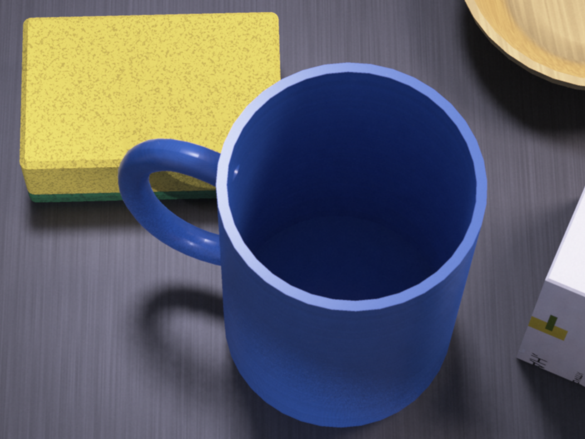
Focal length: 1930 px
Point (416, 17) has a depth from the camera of 0.706 m.
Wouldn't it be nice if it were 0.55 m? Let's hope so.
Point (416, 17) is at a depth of 0.706 m.
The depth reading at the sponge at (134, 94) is 0.658 m.
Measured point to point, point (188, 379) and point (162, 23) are 0.124 m apart.
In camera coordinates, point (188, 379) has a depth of 0.652 m.
